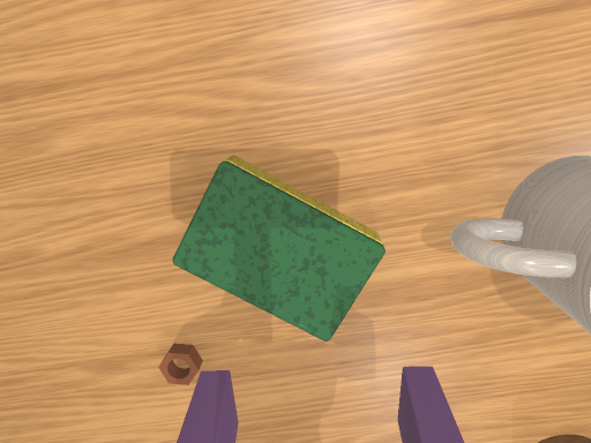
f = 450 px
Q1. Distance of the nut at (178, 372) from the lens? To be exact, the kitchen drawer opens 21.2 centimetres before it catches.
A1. About 25.6 centimetres from the camera.

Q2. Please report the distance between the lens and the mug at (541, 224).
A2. The camera is 19.2 centimetres from the mug at (541, 224).

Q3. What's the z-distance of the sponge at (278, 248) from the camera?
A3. It's roughly 21 centimetres from the lens.

